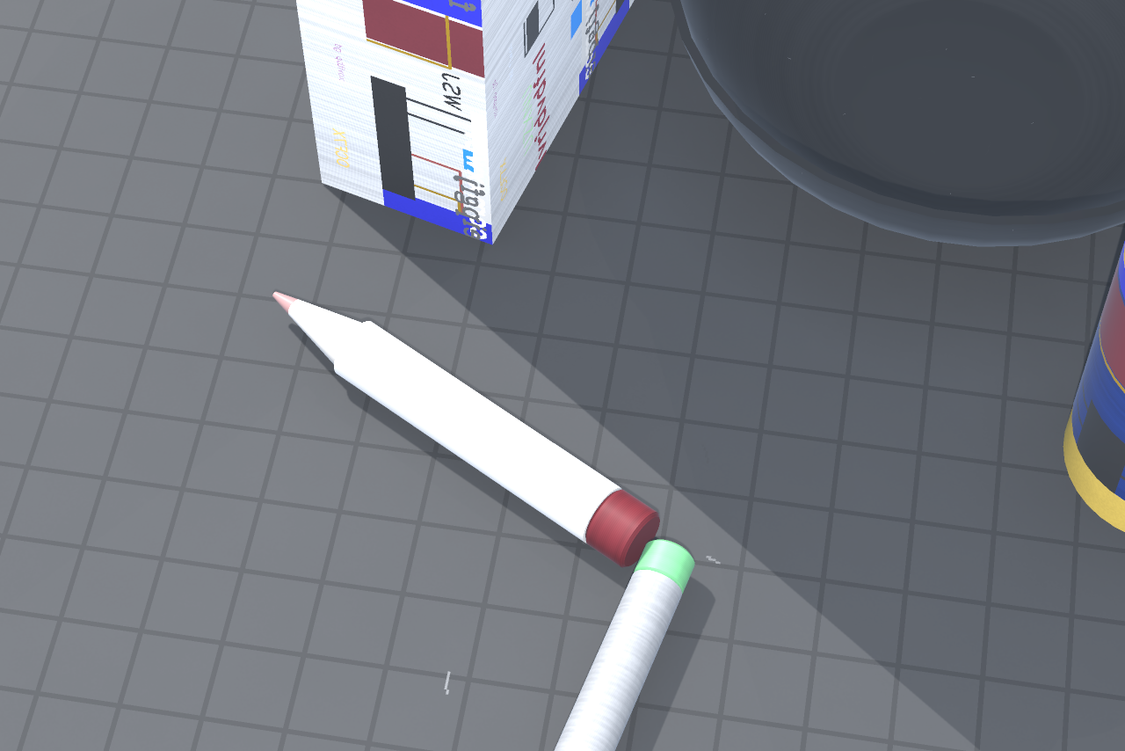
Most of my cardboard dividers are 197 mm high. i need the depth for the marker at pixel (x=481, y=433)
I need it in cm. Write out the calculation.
True span: about 1.8 cm
Edge pixels: (443, 446), (478, 393)
Apparent span = sqrt((478 - 443)^2 + (446 - 393)^2) = 64 px
Focal length: about 2430 px
Distance = focal length * true span / apparent span = 2430 * 1.8 / 64 = 68.3 cm
